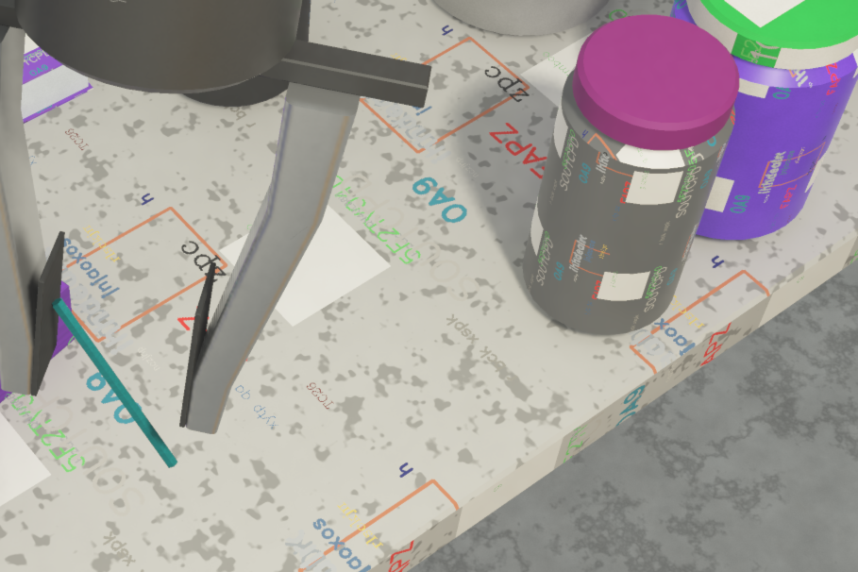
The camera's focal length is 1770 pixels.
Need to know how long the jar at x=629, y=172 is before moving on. ~13.8 cm
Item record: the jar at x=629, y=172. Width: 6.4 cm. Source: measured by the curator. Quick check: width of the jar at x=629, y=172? 6.4 cm
